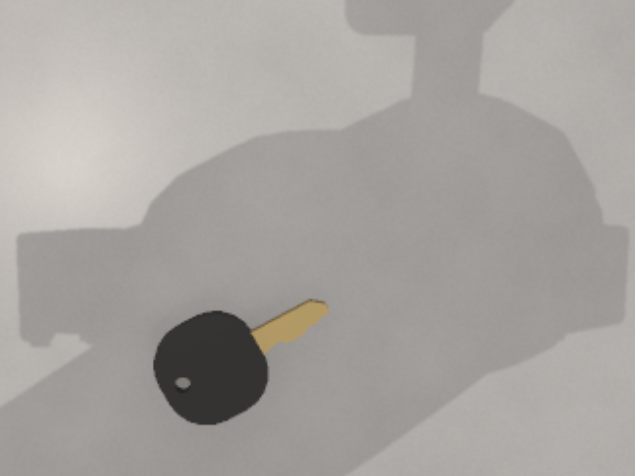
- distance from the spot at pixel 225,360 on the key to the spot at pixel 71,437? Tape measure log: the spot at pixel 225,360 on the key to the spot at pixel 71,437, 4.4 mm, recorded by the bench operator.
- 4.4 mm can't be right. It looks like about 4.4 cm.
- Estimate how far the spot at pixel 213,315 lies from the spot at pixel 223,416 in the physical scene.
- About 2.5 cm apart.
